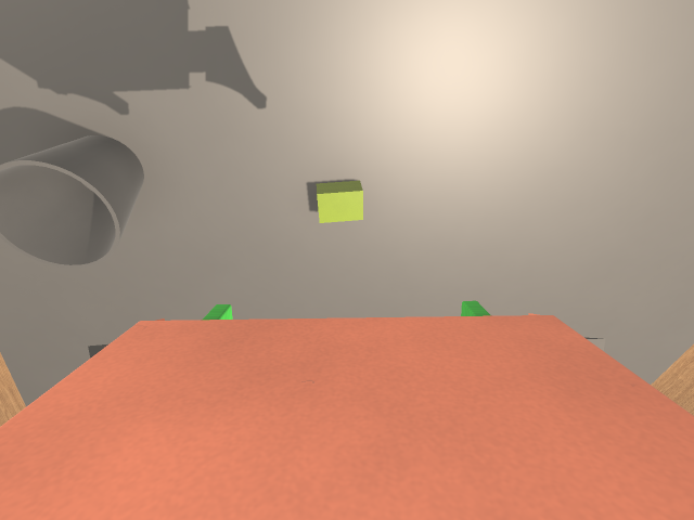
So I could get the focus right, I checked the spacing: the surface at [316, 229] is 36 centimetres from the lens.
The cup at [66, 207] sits 29 centimetres from the camera.
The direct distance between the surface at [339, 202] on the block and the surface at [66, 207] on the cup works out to 21.3 centimetres.
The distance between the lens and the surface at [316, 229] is 36 centimetres.
